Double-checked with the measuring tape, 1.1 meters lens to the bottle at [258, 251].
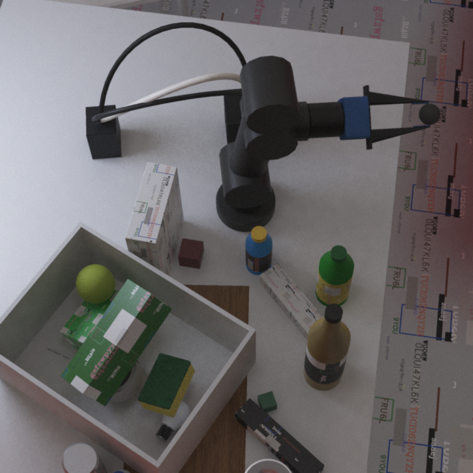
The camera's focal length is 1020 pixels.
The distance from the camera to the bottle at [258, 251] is 1.1 meters.
